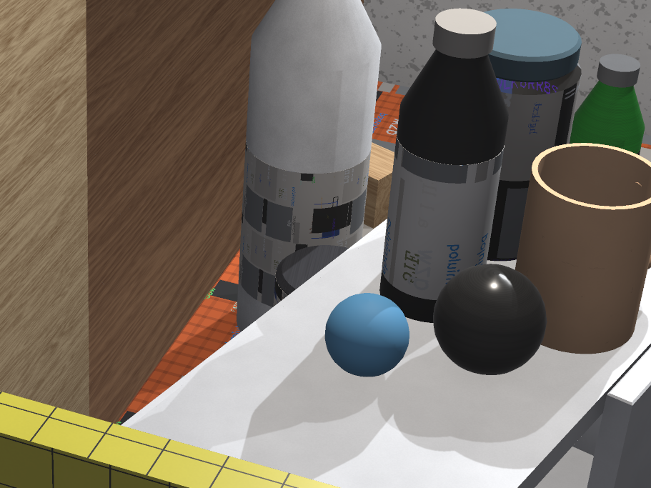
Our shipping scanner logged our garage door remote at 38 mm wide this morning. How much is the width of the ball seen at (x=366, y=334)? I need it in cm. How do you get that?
Distance from the camera ≈ 83.4 cm
Edge pixels: (325, 335), (409, 335)
Size in the image = 409 - 325 = 84 px
Focal length ≈ 1660 px
True size = distance from the camera * size in the image / focal length = 83.4 * 84 / 1660 = 4.2 cm
